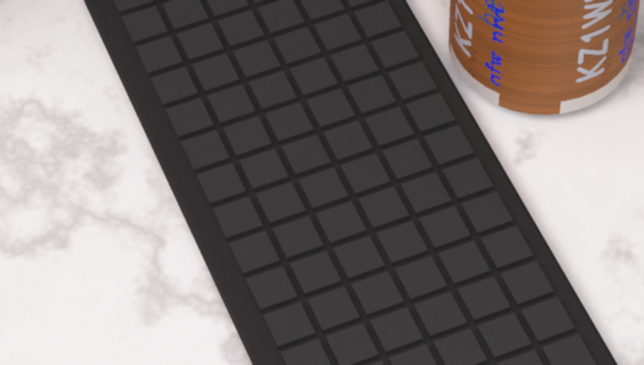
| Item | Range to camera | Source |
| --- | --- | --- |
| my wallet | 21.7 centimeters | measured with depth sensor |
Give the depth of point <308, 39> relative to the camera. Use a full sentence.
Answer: Relative to the camera, point <308, 39> sits at a depth of 97.2 centimeters.
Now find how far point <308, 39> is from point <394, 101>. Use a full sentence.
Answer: Taking depth into account, point <394, 101> and point <308, 39> are 5.1 centimeters apart.
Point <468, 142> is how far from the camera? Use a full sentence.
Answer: The camera is separated from point <468, 142> by 93.6 centimeters.
